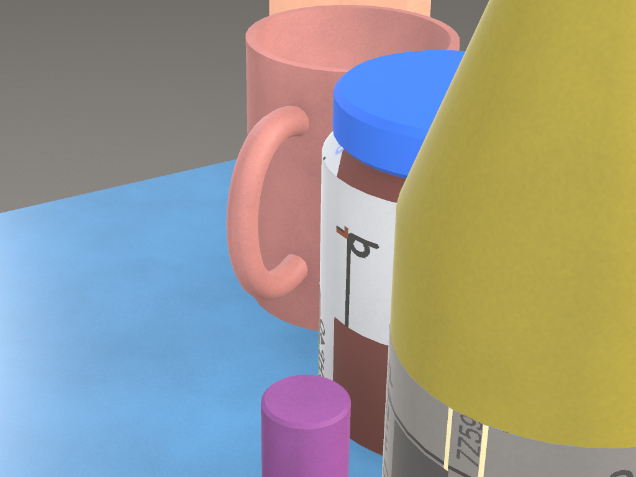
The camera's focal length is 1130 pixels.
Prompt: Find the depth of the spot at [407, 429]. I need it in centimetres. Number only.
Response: 18.7

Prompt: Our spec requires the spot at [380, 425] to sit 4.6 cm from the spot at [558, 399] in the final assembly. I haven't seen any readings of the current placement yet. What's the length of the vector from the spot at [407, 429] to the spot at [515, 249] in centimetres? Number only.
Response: 4.3

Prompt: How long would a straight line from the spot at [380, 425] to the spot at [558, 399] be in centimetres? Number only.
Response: 17.1

